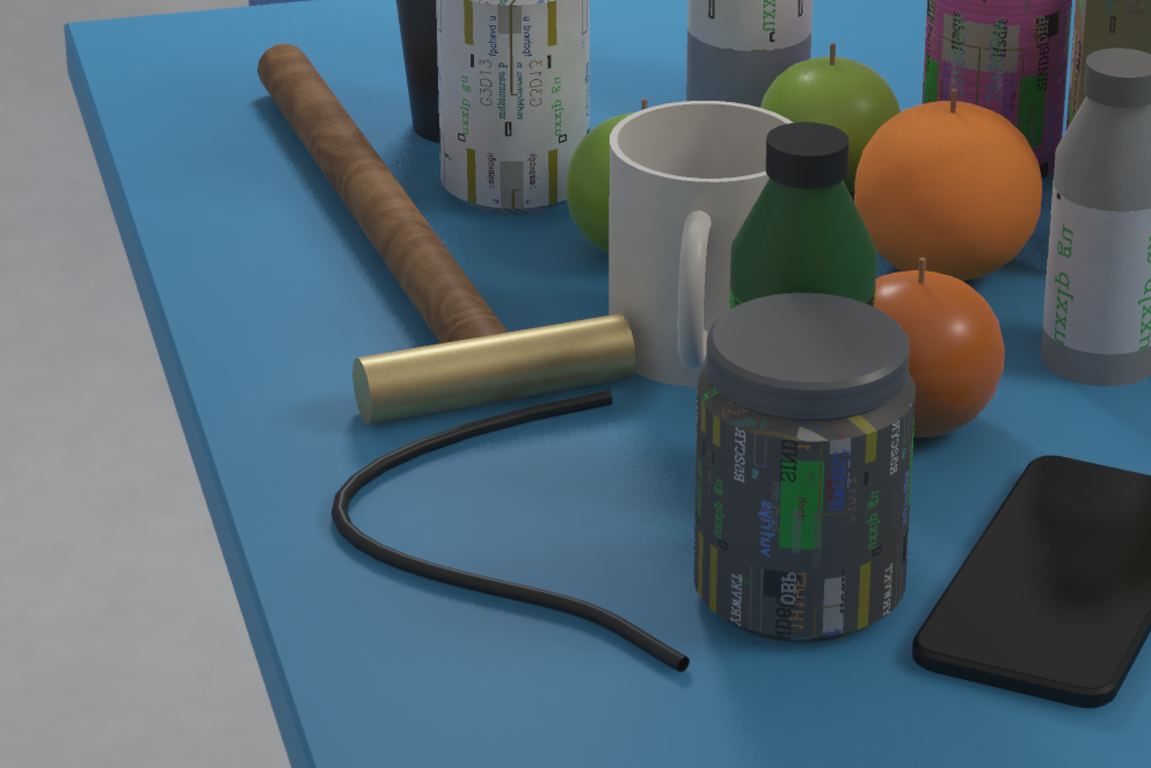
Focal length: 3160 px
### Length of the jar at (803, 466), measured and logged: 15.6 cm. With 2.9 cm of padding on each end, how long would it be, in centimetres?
21.4

